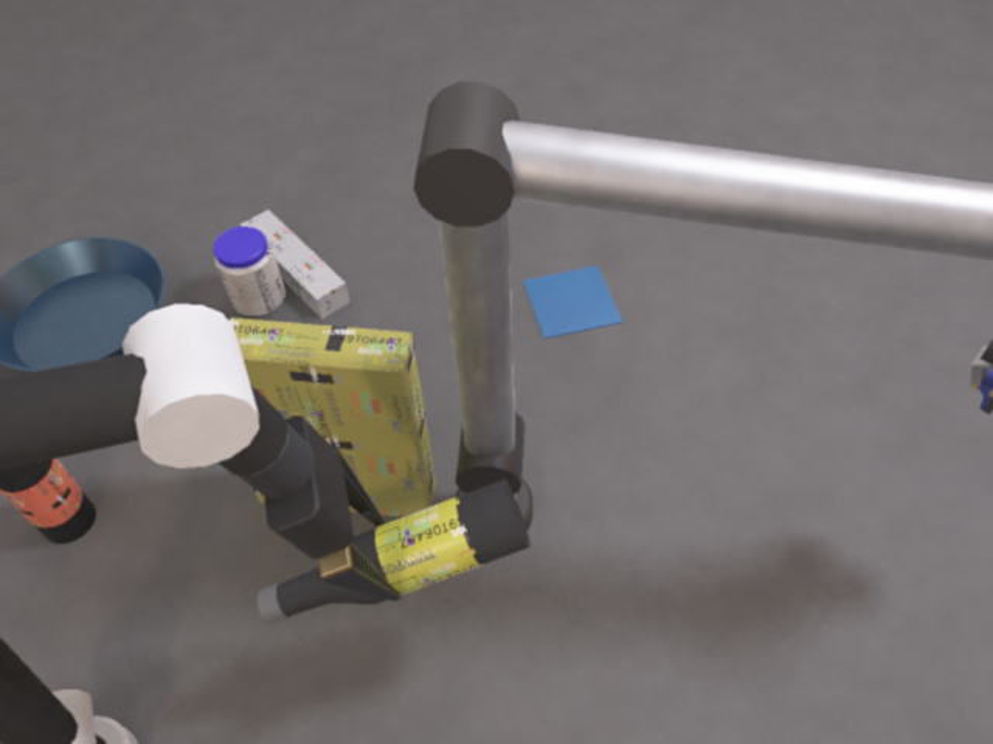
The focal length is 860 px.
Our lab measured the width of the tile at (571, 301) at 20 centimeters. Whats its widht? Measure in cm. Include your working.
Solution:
Actual size = 20.0 cm (given)
No estimate is needed, so the answer is 20.0 cm.
